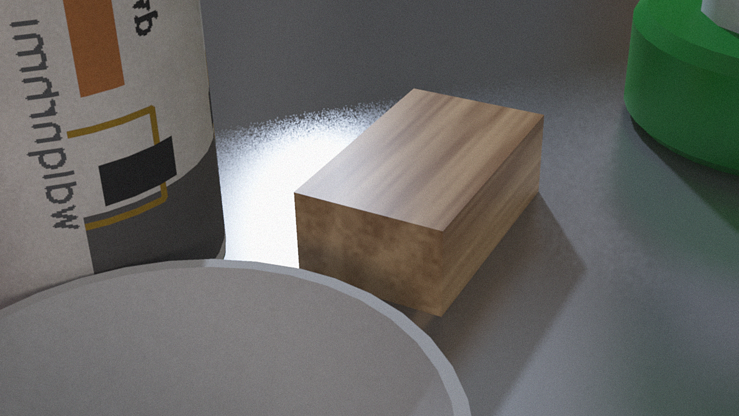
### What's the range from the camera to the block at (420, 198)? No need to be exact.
Roughly 24 cm.

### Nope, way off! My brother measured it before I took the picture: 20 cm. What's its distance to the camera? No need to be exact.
20 cm.

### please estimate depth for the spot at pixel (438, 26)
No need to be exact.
The depth is 33 cm.

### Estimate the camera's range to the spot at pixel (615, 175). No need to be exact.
25 cm from the camera.

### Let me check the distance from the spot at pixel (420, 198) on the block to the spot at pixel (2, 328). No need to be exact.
Straight line: 8 cm.

